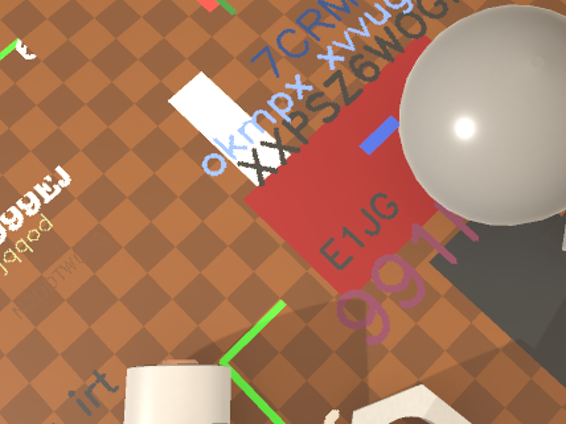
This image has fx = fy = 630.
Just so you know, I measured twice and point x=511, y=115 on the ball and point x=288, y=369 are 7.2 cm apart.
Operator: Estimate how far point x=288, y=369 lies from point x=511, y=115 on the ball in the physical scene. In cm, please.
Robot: 7.2 cm.
